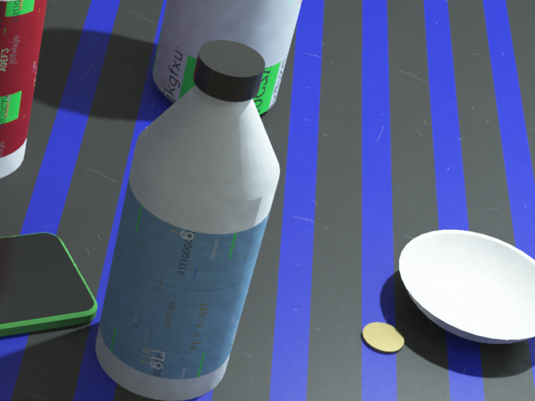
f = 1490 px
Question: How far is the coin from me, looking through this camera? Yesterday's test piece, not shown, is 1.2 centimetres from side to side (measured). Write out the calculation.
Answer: Physical size ≈ 2.3 cm
Edges: (362, 331), (403, 344)
Apparent size = √((403 − 362)² + (344 − 331)²) = 43 px
Depth = focal length × physical size ÷ apparent size = 1490 × 2.3 ÷ 43 = 79.7 cm
